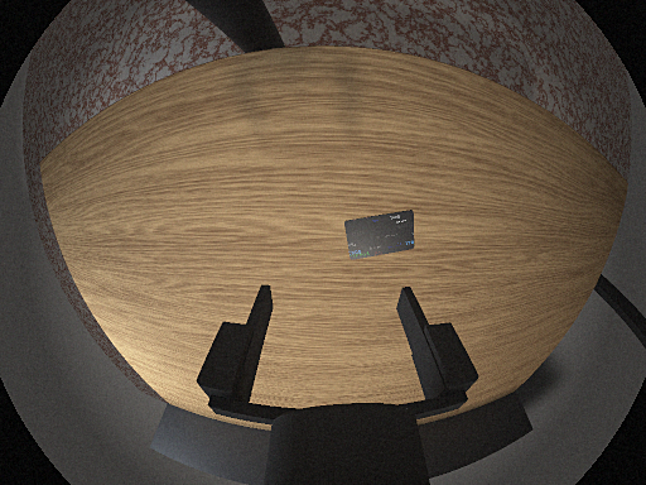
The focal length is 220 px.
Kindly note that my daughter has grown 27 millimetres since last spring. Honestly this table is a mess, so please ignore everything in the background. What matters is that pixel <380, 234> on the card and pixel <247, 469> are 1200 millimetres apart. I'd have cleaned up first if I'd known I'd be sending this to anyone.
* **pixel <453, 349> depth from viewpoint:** 97 millimetres
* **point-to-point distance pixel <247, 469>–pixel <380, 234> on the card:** 1200 millimetres
